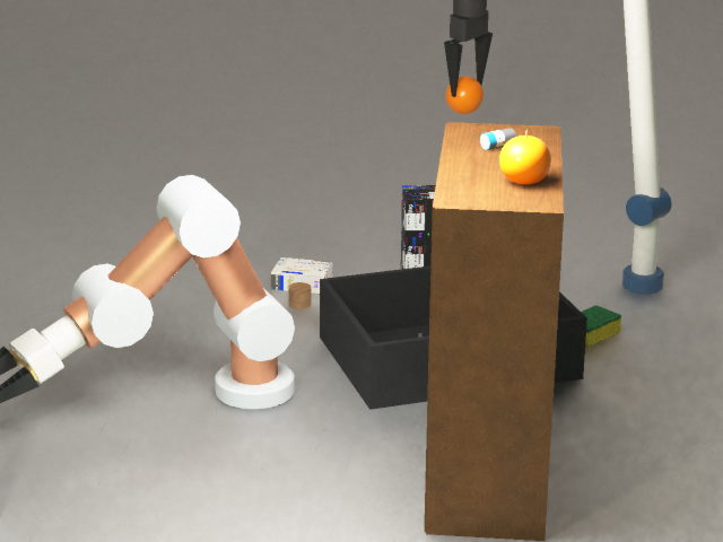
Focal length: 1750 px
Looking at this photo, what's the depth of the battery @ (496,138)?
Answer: 2.65 m
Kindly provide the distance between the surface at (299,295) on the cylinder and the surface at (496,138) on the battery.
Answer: 0.83 m
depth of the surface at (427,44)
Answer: 5.1 m
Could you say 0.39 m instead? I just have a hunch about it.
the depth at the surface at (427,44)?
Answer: 5.1 m
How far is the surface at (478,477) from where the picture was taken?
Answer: 2.59 m
